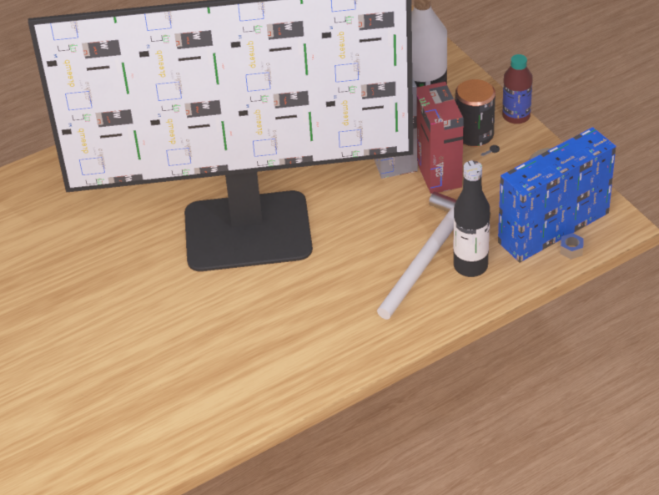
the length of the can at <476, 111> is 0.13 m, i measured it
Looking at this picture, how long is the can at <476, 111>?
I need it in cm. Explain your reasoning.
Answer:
Physical size ≈ 13.0 cm, as given
So the length is 13.0 cm.
